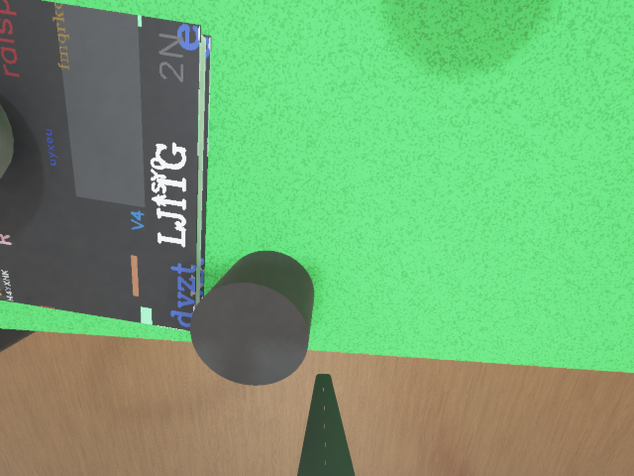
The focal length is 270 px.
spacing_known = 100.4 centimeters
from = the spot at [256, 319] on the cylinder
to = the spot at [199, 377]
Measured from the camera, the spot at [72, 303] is 11.8 centimeters away.
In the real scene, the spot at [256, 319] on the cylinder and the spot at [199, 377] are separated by 100.4 centimeters, point to point.
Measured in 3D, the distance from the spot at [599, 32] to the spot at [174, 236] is 16.6 centimeters.
